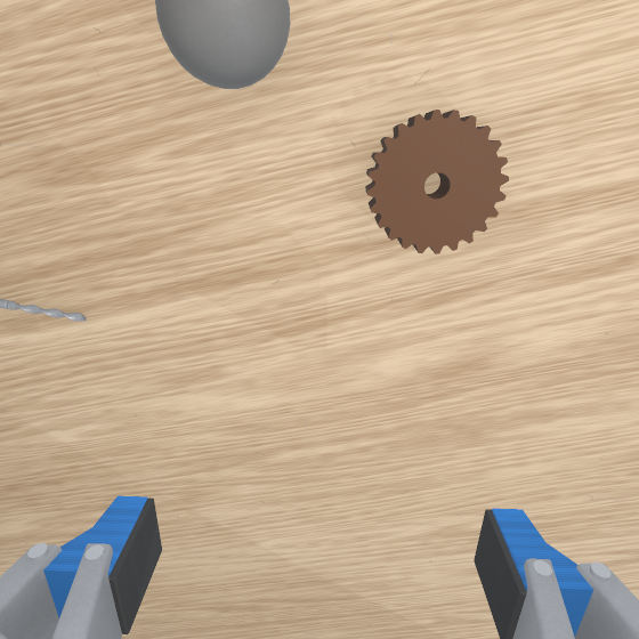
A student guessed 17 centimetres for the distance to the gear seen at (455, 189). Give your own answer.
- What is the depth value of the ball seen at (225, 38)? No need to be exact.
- It's roughly 12 centimetres from the lens.
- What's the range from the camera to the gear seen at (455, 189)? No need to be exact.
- It's about 15 centimetres away.
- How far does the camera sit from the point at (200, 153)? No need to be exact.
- I'd say 17 centimetres.
